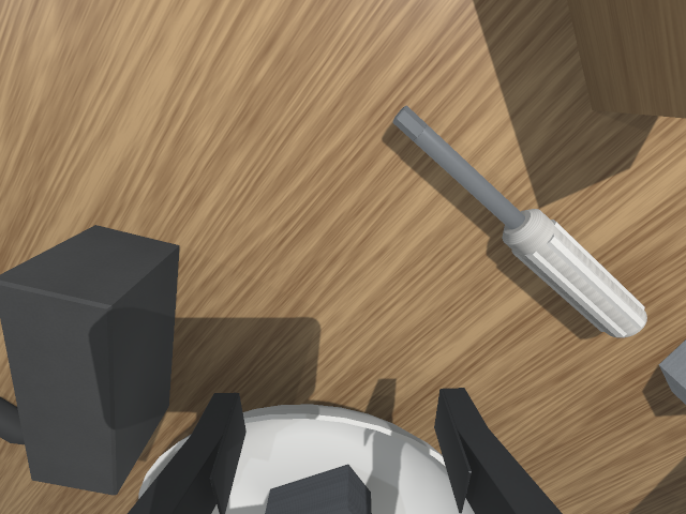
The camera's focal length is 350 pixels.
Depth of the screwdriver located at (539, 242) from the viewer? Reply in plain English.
Close to 134 mm.
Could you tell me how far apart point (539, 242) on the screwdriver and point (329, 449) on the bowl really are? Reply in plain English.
About 164 mm apart.
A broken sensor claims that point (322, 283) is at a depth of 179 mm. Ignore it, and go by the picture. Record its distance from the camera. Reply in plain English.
Approximately 166 mm.
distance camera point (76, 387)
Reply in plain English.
The depth is 130 mm.
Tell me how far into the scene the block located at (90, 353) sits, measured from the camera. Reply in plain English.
About 123 mm.
